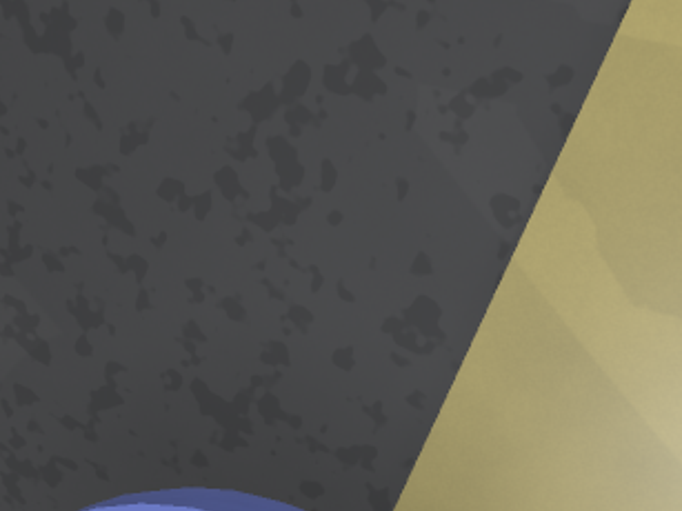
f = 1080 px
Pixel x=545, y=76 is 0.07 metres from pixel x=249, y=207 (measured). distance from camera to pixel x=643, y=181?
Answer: Approximately 0.194 metres.
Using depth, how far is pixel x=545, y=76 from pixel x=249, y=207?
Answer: 0.07 metres.
